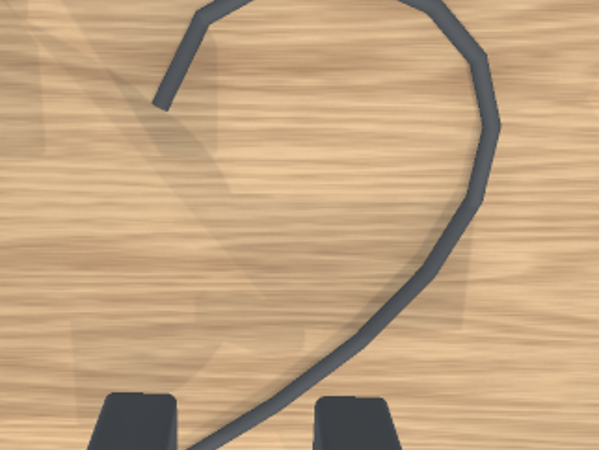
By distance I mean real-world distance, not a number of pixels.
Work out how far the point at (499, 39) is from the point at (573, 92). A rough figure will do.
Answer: 2 centimeters
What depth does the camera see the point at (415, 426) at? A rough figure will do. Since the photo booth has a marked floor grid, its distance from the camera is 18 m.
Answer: Roughly 18 centimeters. The 18 m figure must have the wrong number or unit.
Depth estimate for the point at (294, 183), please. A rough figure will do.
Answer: 16 centimeters
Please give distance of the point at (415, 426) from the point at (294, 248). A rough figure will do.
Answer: 5 centimeters
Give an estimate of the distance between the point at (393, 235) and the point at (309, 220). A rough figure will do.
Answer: 2 centimeters
